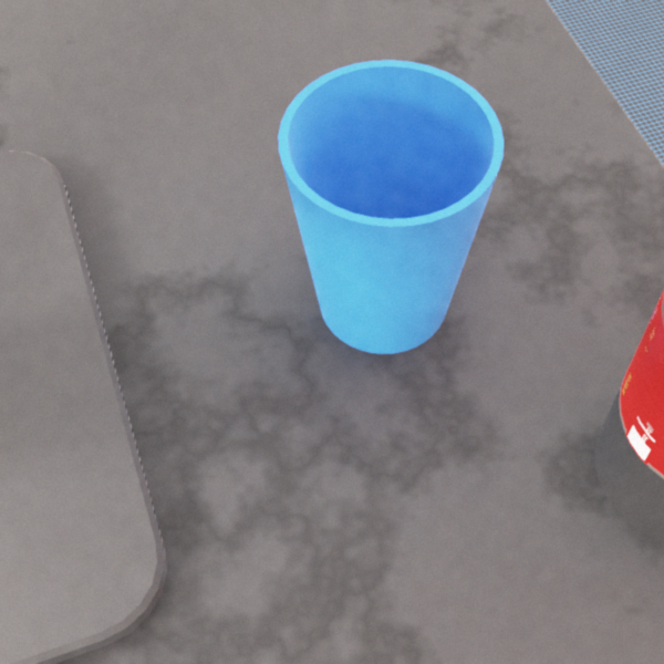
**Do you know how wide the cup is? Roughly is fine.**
I'd put it at 3 inches.

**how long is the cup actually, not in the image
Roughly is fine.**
Roughly 4 inches.

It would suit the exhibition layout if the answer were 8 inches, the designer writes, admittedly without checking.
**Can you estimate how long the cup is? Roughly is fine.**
I'd say 4 inches.

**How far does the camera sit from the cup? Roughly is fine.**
15 inches from the camera.

